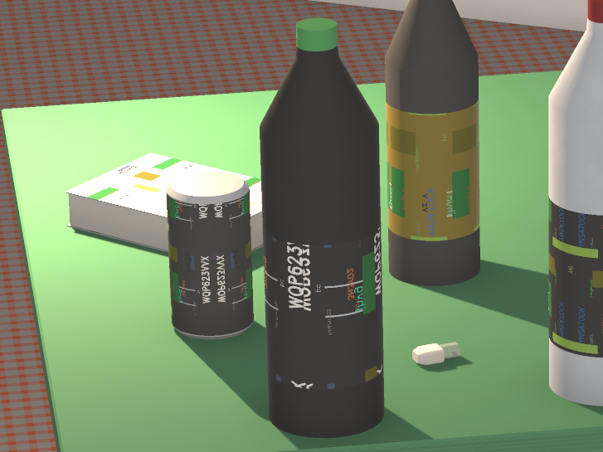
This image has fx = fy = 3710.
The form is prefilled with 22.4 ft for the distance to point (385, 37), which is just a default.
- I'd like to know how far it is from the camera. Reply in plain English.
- Relative to the camera, point (385, 37) sits at a depth of 21.6 ft.
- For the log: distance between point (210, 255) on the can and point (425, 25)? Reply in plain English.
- Going straight from point (210, 255) on the can to point (425, 25) covers 0.9 ft.
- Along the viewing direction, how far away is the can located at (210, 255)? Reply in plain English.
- The camera is separated from the can located at (210, 255) by 9.6 ft.
